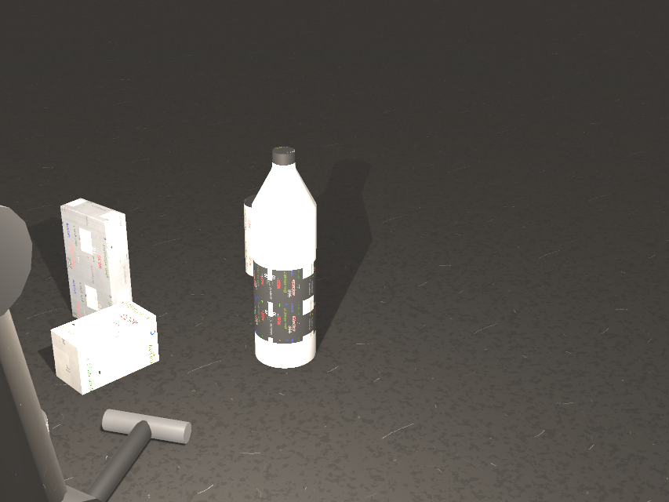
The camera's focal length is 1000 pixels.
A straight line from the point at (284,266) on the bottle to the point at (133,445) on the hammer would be 30.9 centimetres long.
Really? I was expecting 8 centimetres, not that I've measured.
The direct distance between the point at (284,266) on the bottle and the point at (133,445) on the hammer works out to 30.9 centimetres.
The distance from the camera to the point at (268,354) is 141.7 centimetres.
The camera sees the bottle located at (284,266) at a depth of 135 centimetres.
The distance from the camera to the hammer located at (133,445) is 121.4 centimetres.
